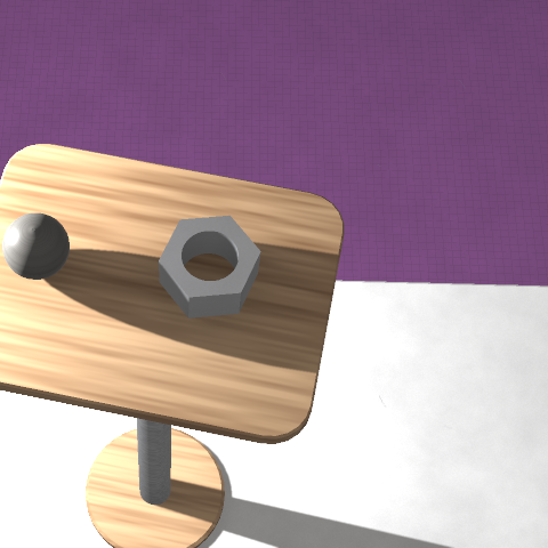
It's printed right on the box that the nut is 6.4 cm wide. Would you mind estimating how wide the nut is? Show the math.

Real size = 6.4 cm (given)
No estimate is needed, so the answer is 6.4 cm.
